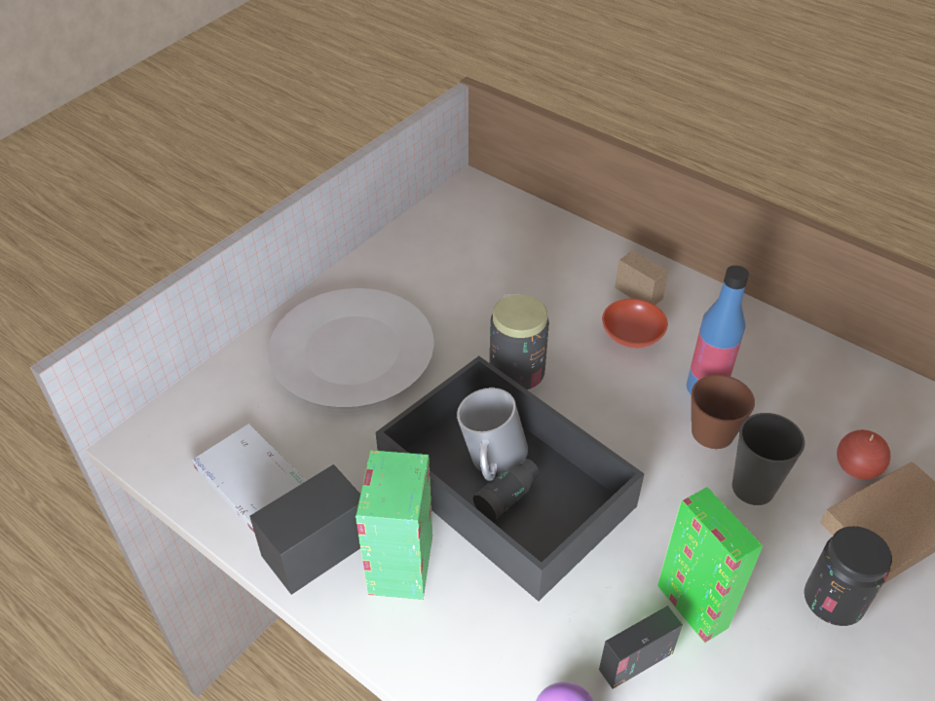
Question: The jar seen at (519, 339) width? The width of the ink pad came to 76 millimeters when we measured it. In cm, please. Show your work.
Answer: Distance from the camera ≈ 136.0 cm
Edges: (490, 338), (547, 343)
Size in the image = √((547 - 490)² + (343 - 338)²) = 57 px
Focal length ≈ 950 px
Actual size = distance from the camera × size in the image / focal length = 136.0 × 57 / 950 = 8.2 cm
